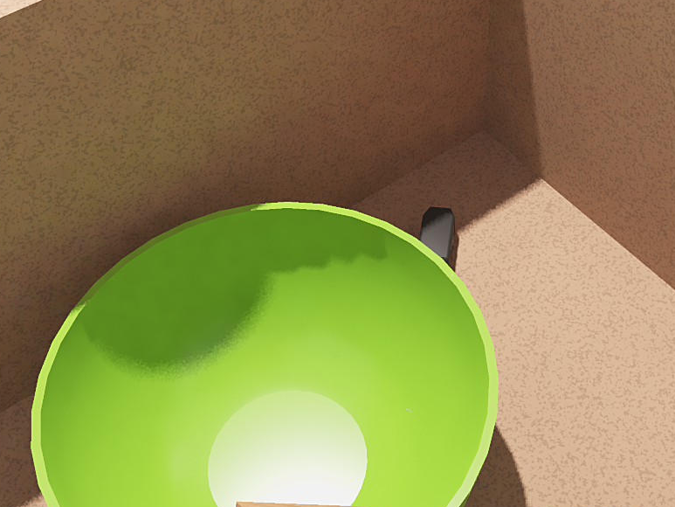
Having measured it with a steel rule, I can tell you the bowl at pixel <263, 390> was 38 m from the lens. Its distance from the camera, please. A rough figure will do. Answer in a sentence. 38 m can't be right. It looks like about 38 cm.
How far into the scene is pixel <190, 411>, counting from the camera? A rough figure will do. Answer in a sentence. I'd say 38 cm.
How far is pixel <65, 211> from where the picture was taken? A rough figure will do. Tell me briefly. Close to 34 cm.
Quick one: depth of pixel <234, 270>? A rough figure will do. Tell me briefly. Depth: 38 cm.
